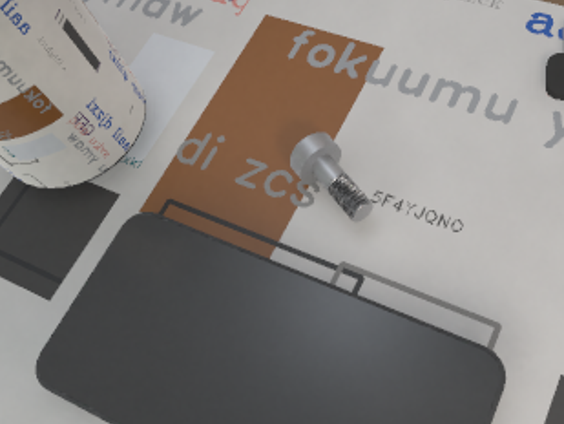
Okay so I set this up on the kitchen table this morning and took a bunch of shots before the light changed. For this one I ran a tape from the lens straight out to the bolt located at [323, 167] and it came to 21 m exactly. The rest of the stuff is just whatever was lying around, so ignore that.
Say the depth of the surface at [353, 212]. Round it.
20 centimeters

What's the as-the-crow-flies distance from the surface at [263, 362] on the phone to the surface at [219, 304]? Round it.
3 centimeters

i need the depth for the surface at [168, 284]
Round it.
21 centimeters

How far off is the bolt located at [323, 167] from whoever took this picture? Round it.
21 m can't be right. It looks like about 21 centimeters.

